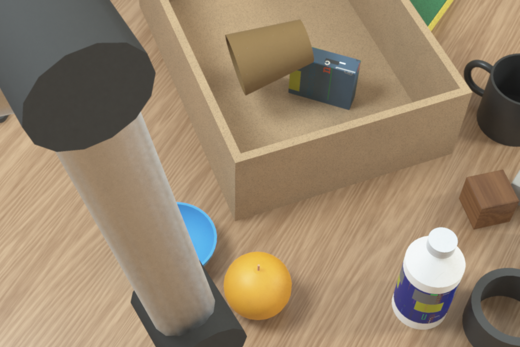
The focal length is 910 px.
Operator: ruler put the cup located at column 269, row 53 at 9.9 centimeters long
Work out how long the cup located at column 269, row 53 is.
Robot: 9.9 centimeters
